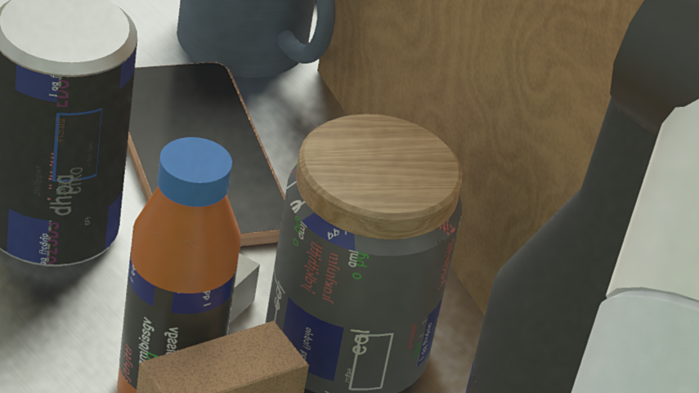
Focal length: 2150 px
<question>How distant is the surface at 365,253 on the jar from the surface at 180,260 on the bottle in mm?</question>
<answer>Straight line: 81 mm.</answer>
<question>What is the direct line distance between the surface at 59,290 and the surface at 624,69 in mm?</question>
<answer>roughly 513 mm</answer>
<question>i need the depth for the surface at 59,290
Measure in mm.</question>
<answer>The camera is 1026 mm from the surface at 59,290.</answer>
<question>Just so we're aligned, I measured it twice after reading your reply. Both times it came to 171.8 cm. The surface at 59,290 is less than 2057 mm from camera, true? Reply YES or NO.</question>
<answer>YES</answer>
